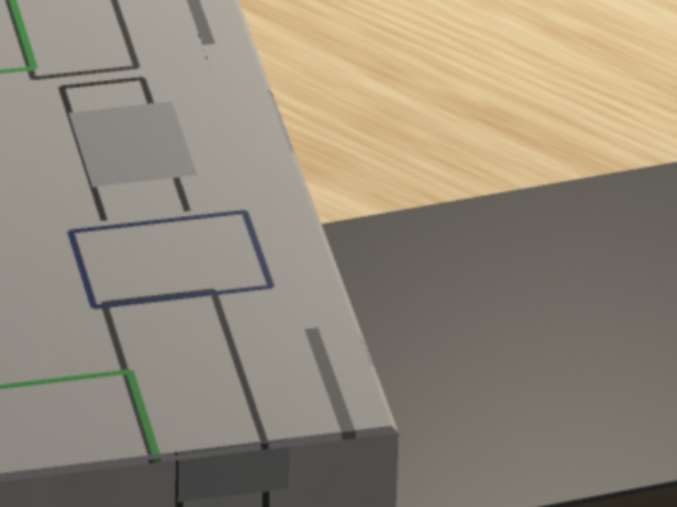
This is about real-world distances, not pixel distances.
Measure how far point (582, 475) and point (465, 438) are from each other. ~2.4 centimetres
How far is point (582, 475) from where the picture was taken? ~107.4 centimetres
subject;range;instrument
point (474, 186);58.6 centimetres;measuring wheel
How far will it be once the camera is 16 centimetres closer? 42.6 centimetres
